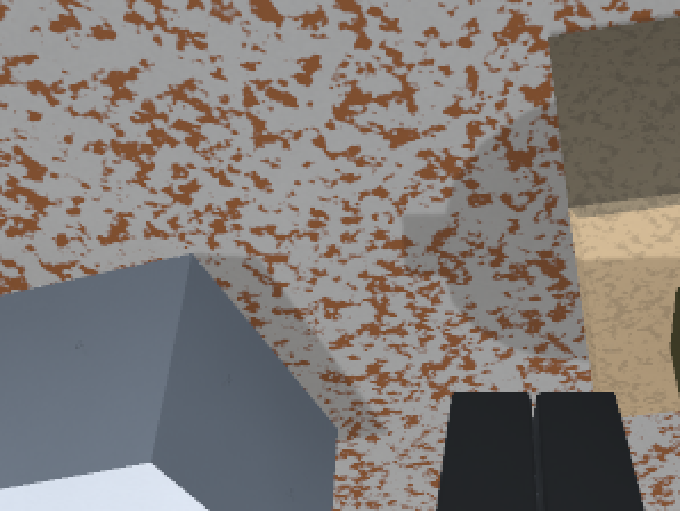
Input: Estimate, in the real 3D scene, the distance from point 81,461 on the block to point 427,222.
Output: 5.5 cm
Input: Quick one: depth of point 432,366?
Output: 16.3 cm
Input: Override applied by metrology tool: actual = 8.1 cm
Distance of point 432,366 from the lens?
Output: 8.1 cm
